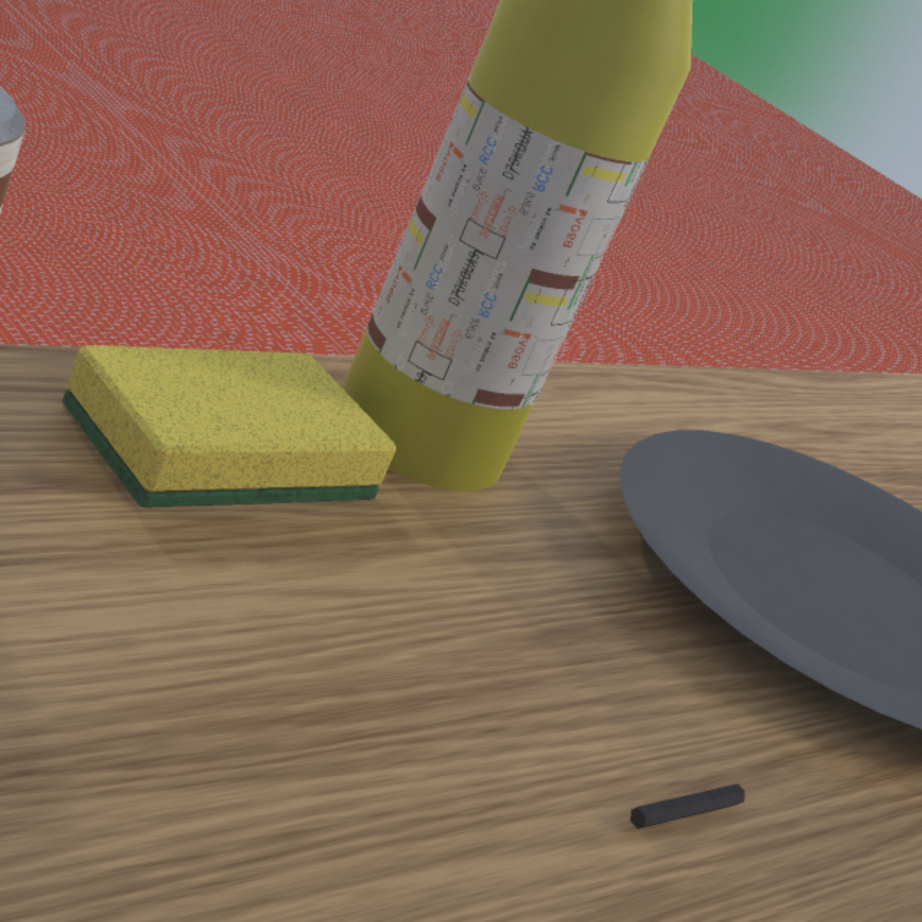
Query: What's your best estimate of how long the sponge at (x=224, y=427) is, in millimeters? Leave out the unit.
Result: 115
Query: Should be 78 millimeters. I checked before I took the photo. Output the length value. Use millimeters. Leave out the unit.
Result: 78
